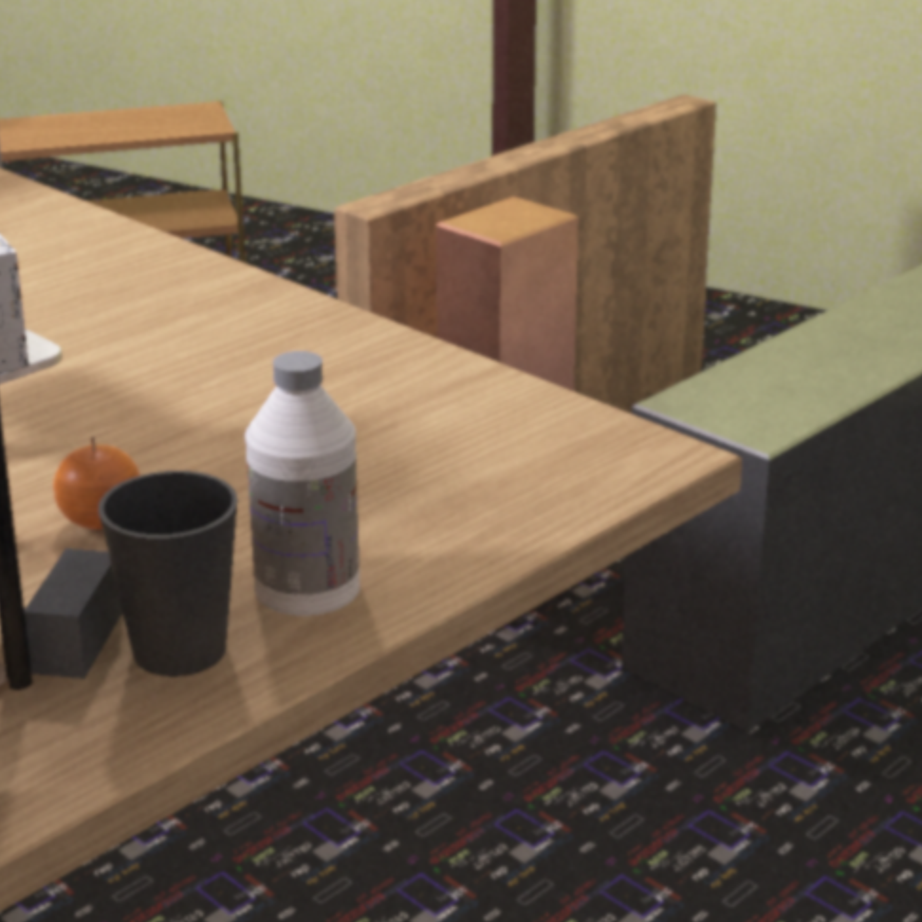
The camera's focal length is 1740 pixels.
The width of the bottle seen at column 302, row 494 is 6.4 cm.
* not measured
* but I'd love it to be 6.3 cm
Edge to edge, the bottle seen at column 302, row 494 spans 6.4 cm.
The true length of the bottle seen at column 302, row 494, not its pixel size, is 16.5 cm.
